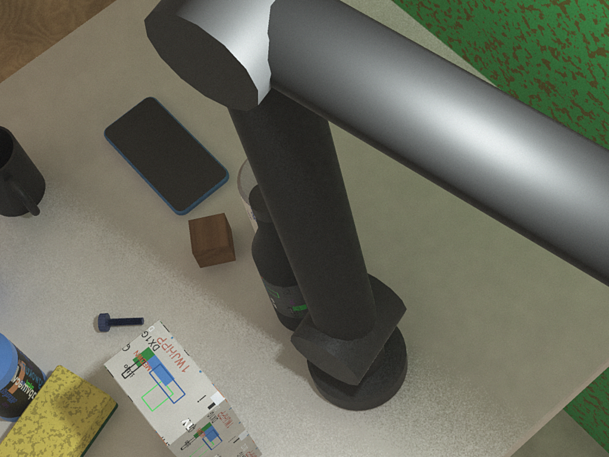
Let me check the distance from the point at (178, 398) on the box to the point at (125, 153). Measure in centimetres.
40.4 centimeters
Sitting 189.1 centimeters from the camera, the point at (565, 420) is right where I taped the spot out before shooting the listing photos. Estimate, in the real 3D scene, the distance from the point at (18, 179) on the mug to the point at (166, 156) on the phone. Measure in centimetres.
16.3 centimeters
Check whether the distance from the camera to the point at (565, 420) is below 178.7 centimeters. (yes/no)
No
